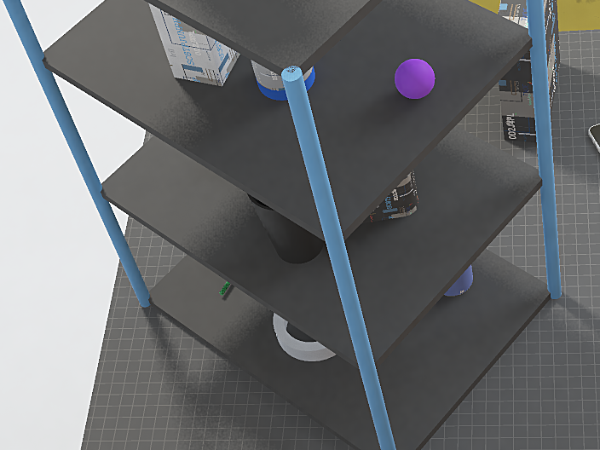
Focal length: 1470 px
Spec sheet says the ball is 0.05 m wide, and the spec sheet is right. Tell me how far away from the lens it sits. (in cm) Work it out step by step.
Real span = 5.0 cm (as stated)
Edges: (395, 78), (434, 78)
Span in the image = 434 - 395 = 39 px
Distance = focal length × real span / span in the image = 1470 × 5.0 / 39 = 188.5 cm
